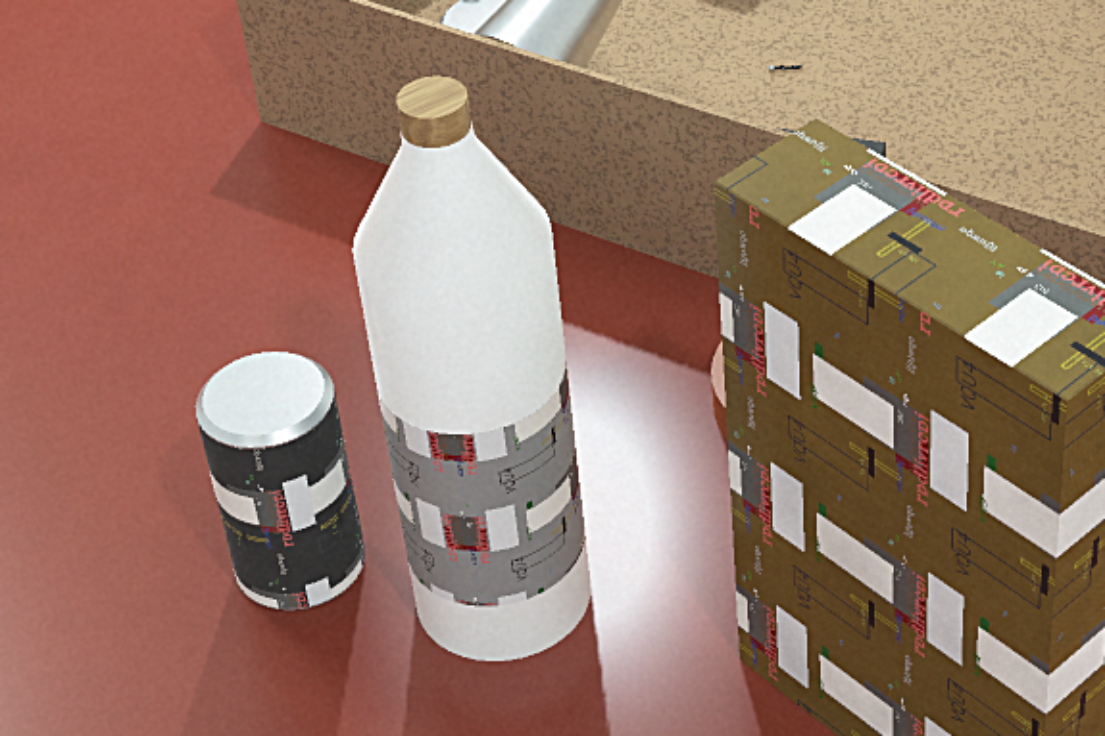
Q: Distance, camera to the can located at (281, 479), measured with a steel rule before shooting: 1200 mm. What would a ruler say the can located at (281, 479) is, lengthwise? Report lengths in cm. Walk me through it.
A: Depth ≈ 120.0 cm (given)
Edge pixels: (255, 354), (306, 606)
Size in the image = sqrt((306 - 255)^2 + (606 - 354)^2) = 257 px
Focal length ≈ 2420 px
Physical size = depth * size in the image / focal length = 120.0 * 257 / 2420 = 12.7 cm
